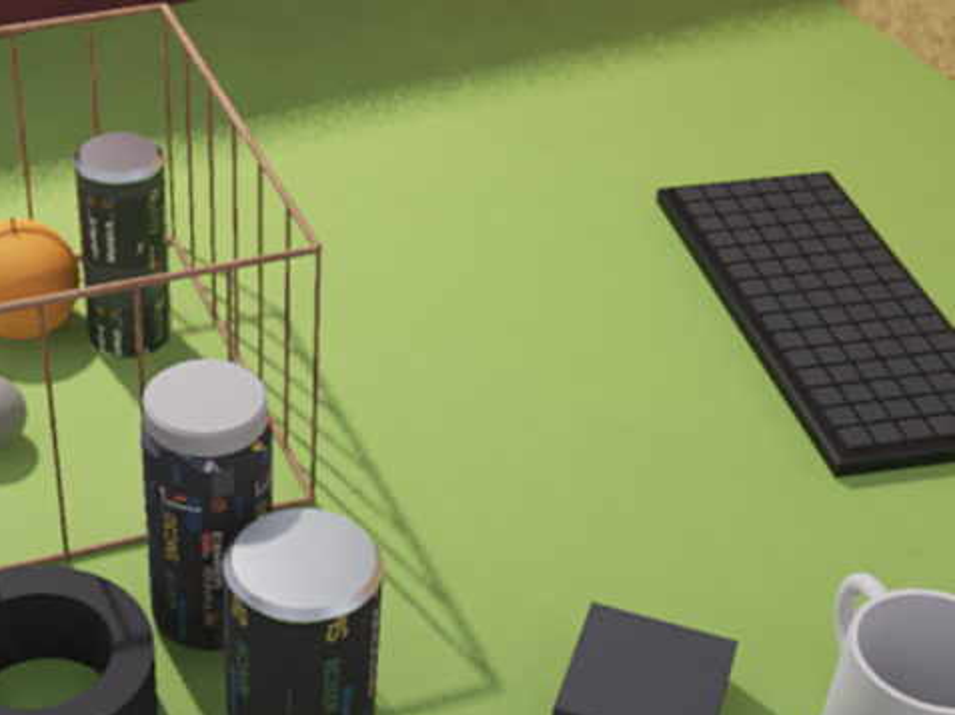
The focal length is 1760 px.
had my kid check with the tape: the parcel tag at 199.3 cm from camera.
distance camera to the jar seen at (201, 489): 83.3 cm.
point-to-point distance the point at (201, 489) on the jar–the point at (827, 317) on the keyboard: 48.5 cm.
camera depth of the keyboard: 111.6 cm.
